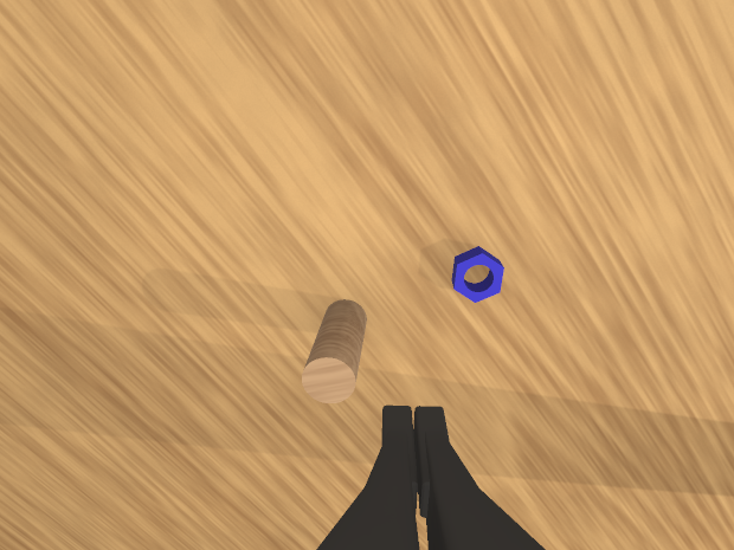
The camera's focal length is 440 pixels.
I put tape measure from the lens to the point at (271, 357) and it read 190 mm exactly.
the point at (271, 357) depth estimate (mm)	190
